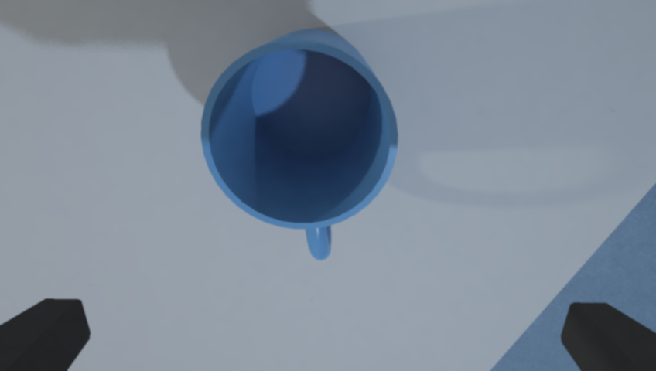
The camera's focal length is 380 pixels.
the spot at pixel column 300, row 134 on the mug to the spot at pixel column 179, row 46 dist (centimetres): 8.4
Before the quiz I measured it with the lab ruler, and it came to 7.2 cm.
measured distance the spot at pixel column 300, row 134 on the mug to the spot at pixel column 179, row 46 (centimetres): 7.2
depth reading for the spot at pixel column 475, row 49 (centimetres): 18.5
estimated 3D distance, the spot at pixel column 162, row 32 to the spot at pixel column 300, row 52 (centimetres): 6.7
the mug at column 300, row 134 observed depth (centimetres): 20
